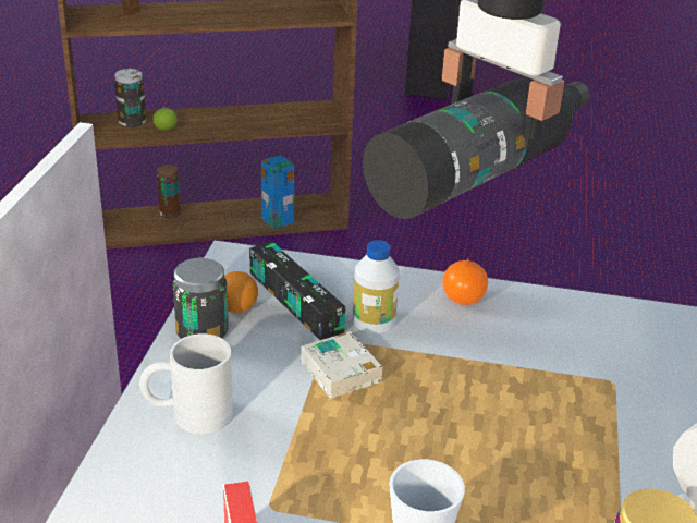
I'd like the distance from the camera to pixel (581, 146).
351 centimetres from the camera.

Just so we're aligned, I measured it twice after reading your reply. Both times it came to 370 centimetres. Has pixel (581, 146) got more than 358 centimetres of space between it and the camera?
Yes

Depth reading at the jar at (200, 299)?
Depth: 135 centimetres.

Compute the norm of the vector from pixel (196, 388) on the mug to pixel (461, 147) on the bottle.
It comes to 43 centimetres.

